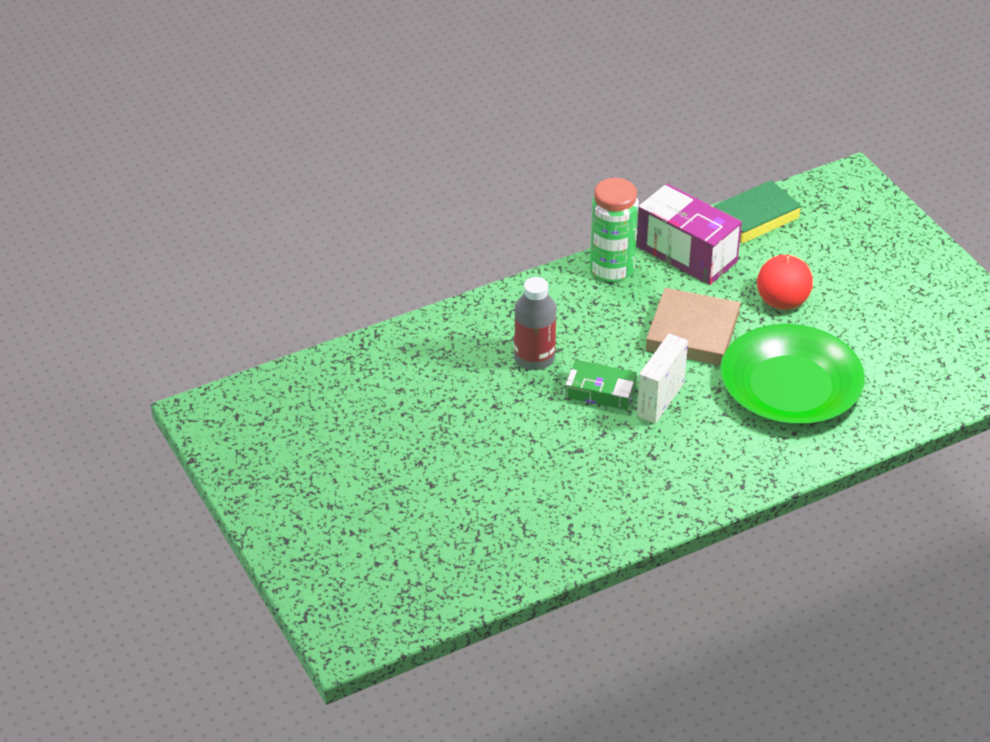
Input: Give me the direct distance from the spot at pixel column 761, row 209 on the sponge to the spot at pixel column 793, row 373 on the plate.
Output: 0.31 m.
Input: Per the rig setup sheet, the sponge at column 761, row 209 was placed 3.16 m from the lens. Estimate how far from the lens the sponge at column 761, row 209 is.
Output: 3.16 m.
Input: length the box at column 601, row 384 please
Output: 0.08 m.
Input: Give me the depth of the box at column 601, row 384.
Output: 2.9 m.
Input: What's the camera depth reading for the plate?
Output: 2.95 m.
